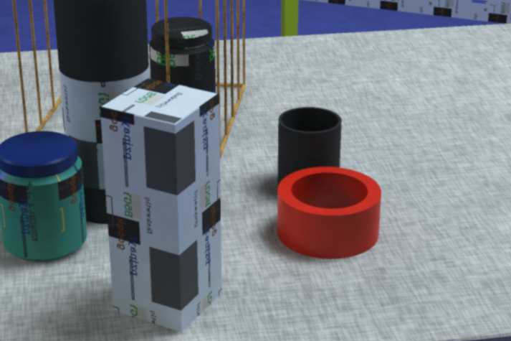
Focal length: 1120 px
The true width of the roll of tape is 10 centimetres.
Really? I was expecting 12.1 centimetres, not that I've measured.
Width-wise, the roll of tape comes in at 10 centimetres.
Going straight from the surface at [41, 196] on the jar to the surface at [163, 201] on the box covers 17 centimetres.
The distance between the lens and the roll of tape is 106.4 centimetres.
